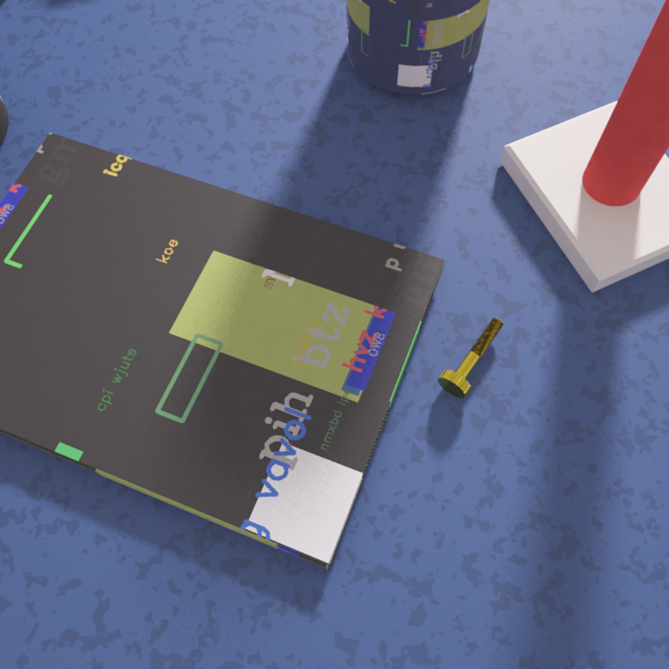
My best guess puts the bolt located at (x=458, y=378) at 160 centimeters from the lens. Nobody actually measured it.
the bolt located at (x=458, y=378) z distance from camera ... 30 centimeters
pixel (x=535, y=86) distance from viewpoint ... 39 centimeters
